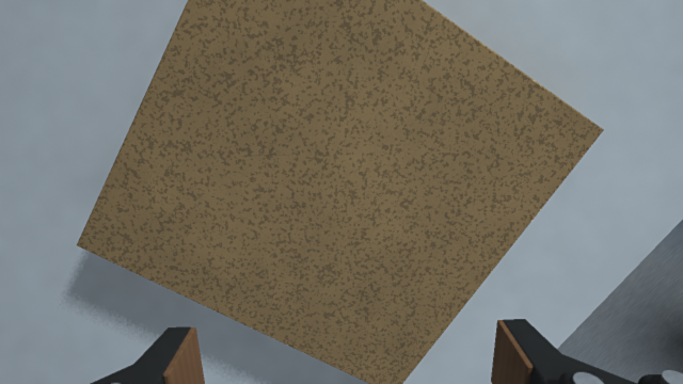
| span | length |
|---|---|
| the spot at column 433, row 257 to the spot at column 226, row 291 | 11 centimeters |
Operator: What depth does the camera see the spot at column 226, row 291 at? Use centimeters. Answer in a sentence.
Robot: The camera is 20 centimeters from the spot at column 226, row 291.
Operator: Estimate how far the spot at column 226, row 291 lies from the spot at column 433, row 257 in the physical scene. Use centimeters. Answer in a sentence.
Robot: I get 11 centimeters.
